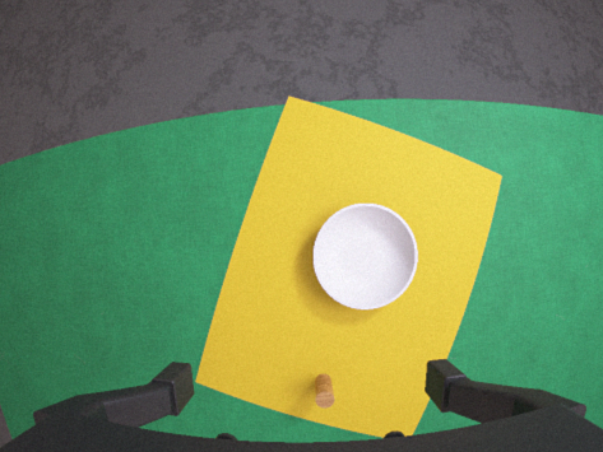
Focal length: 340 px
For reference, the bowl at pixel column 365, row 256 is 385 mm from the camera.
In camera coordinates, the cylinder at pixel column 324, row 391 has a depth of 330 mm.
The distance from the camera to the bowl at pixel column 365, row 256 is 385 mm.
